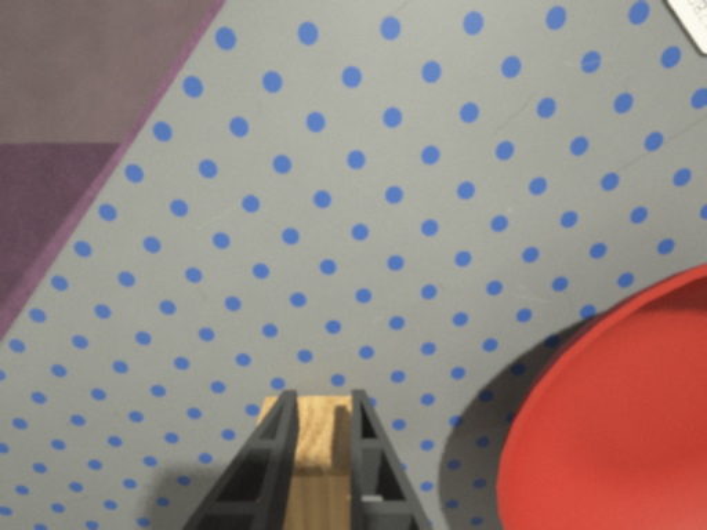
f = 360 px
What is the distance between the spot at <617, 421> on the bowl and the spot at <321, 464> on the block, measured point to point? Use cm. 11.7
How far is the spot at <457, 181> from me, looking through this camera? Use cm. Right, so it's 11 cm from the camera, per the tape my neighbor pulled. 11
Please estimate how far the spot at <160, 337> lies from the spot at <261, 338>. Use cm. 3.5
